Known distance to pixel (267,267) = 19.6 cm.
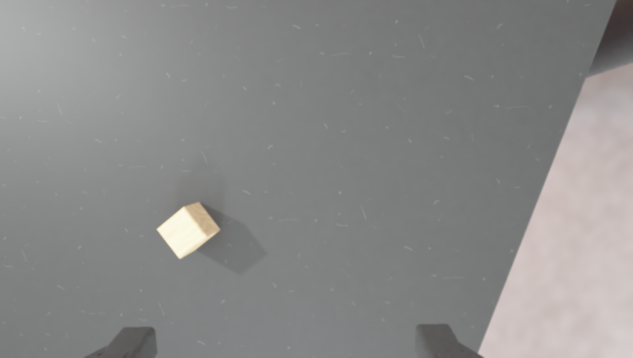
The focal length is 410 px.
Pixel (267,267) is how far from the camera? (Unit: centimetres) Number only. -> 19.6
